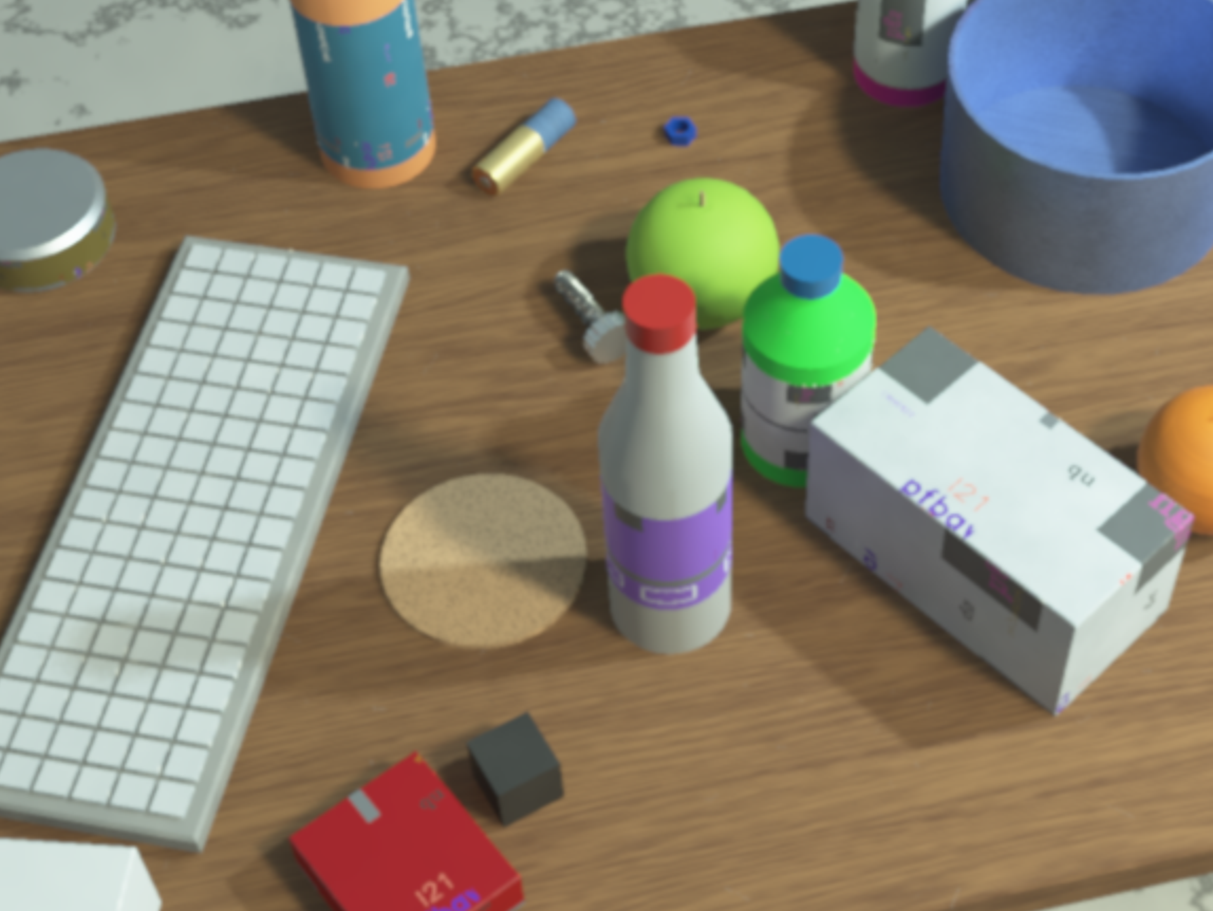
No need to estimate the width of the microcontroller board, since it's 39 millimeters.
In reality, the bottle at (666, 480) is 57 millimeters wide.
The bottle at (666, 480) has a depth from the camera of 963 millimeters.
